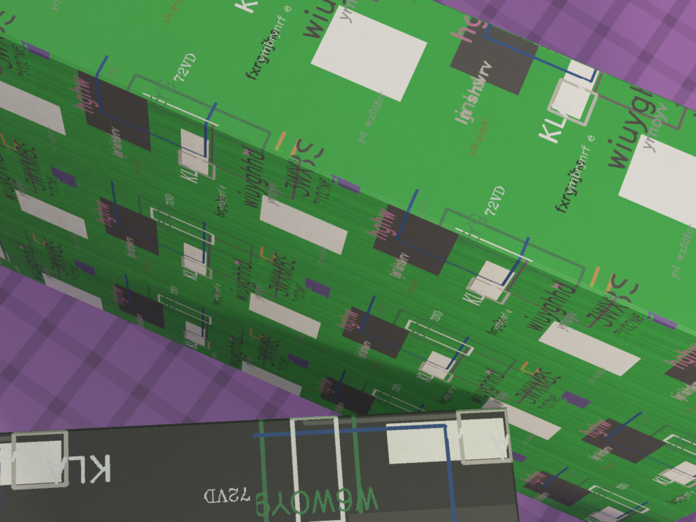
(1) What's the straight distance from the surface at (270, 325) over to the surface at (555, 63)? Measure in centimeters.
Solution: about 14.4 cm
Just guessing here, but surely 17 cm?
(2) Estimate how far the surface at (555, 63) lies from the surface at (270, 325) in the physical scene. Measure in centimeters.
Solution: about 14.4 cm
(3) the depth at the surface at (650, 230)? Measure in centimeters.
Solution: about 31.5 cm
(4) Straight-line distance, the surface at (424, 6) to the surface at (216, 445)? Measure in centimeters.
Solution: about 14 cm
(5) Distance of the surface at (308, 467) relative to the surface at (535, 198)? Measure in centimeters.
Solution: about 11.9 cm
